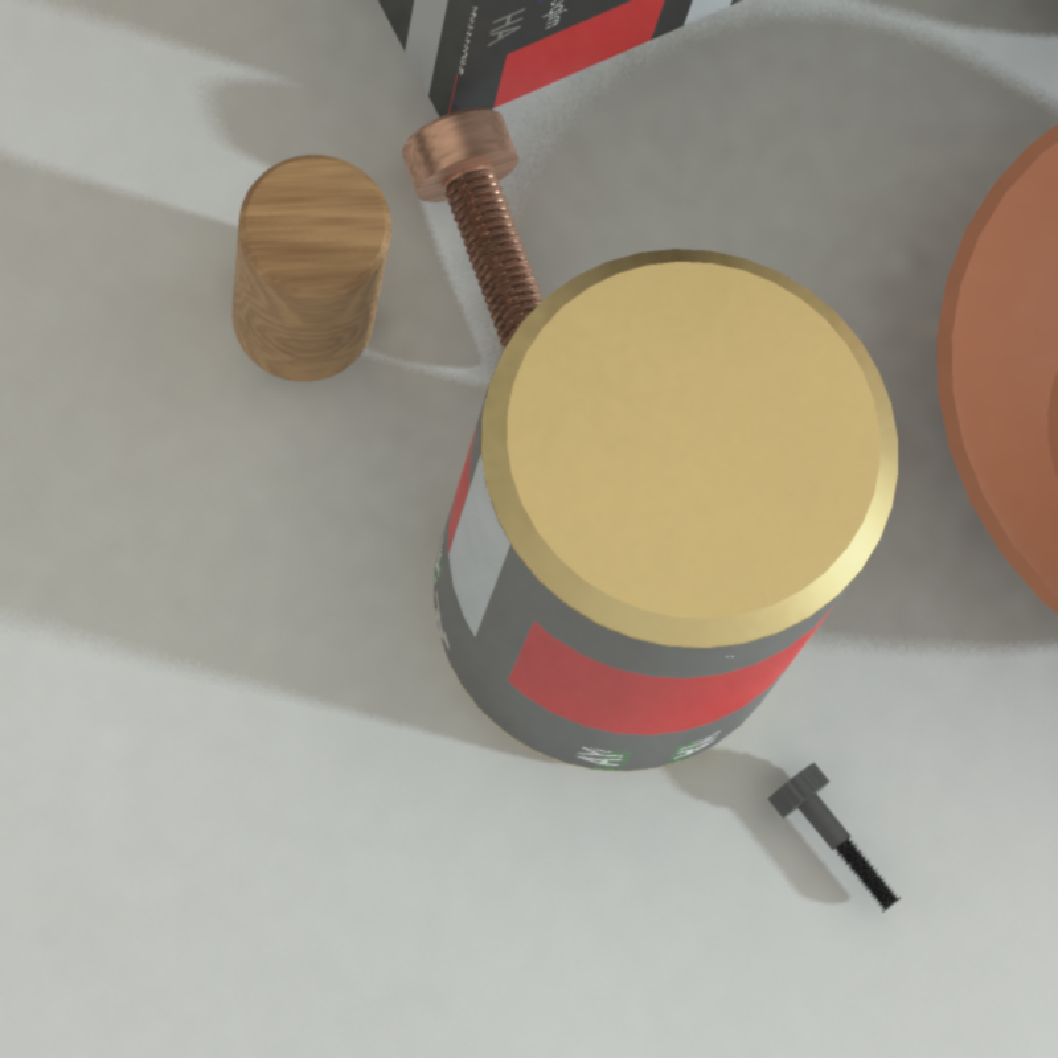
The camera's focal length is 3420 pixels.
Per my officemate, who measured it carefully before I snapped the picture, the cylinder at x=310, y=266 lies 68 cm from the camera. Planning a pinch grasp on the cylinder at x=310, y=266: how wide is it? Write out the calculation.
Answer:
Distance from the camera = 68.0 cm (from the question)
Edge pixels: (237, 254), (381, 282)
Size in pixels = sqrt((381 - 237)^2 + (282 - 254)^2) = 147 px
True size = distance from the camera * size in pixels / focal length = 68.0 * 147 / 3420 = 2.9 cm
